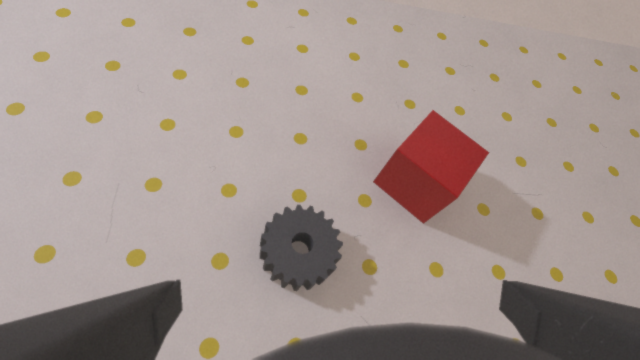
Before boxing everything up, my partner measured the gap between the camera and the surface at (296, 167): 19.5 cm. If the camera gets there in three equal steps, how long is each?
That would be 6.5 cm.
